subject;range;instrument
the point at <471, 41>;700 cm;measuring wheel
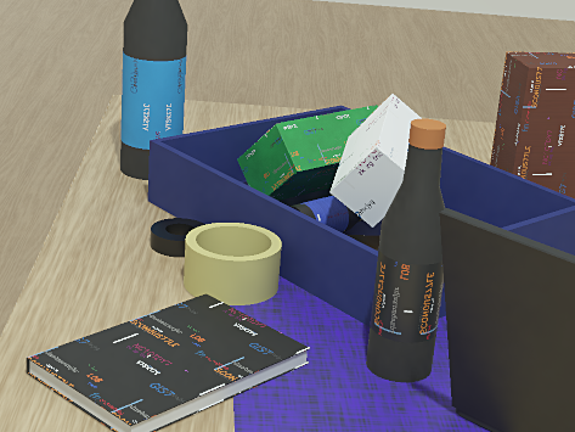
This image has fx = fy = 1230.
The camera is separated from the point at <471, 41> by 700 cm.
